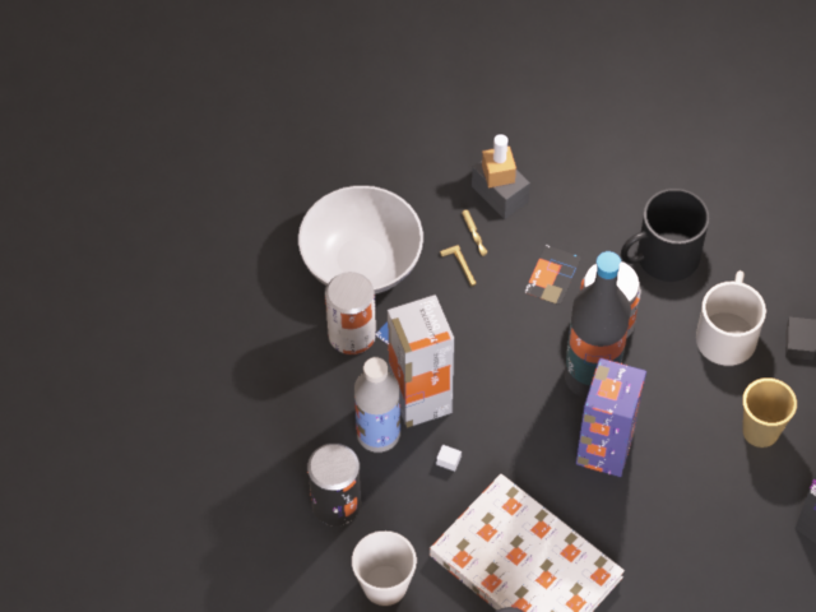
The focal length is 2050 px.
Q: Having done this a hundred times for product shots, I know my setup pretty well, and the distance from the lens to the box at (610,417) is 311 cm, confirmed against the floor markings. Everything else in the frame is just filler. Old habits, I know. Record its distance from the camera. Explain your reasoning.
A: Distance = 311.0 cm (given)
Answer: 311.0 cm
